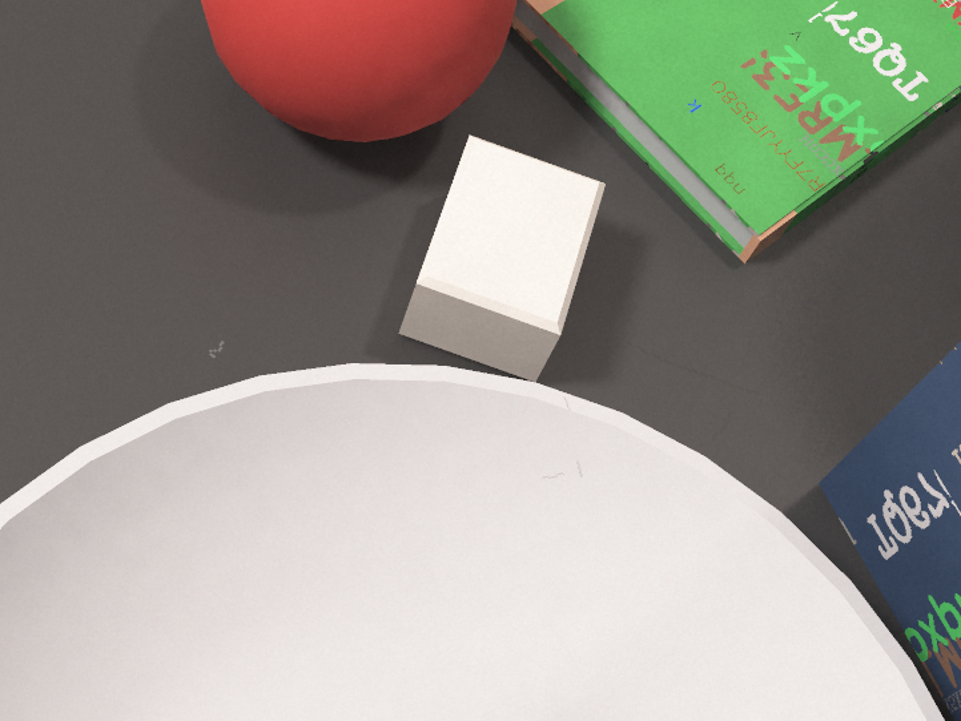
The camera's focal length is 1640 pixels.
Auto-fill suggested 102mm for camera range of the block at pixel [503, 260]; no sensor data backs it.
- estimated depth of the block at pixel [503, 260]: 306mm
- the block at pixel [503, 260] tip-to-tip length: 41mm
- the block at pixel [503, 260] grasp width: 28mm
